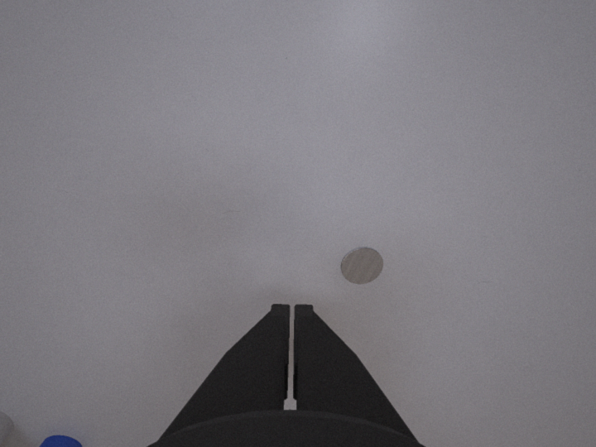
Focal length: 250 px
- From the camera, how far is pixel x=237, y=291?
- Approx. 5.9 inches
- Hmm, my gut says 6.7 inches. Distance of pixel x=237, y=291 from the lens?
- Approx. 5.9 inches
